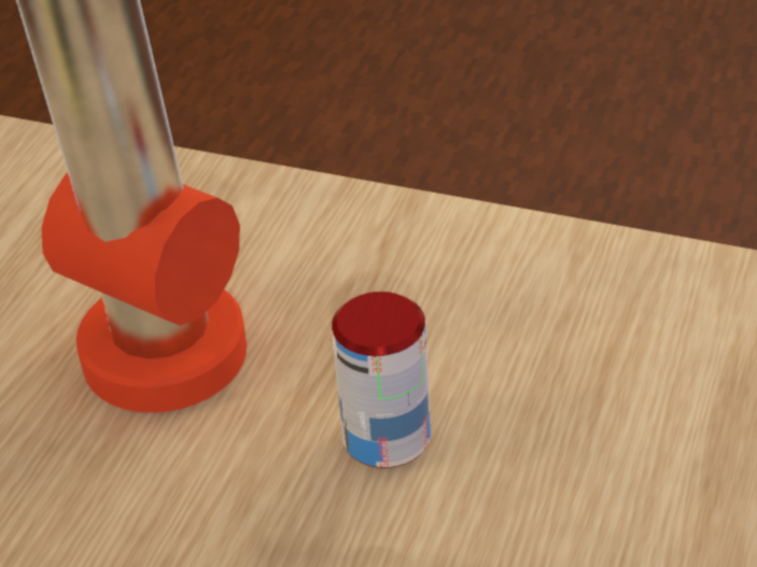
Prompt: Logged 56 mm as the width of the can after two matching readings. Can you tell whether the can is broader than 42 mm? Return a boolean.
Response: true

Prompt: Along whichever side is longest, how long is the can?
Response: 116 mm

